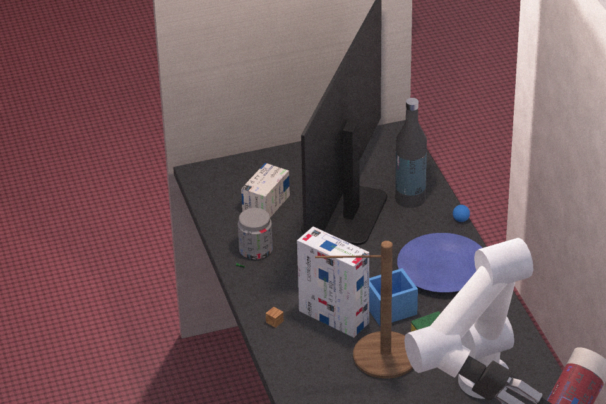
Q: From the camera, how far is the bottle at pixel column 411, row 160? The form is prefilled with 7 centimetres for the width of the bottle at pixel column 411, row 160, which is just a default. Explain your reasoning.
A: Actual span ≈ 7.4 cm
Edge pixels: (395, 152), (426, 153)
Span in the image = √((426 − 395)² + (153 − 152)²) = 31 px
Focal length ≈ 1900 px
Distance = focal length × actual span / span in the image = 1900 × 7.4 / 31 = 453.5 cm
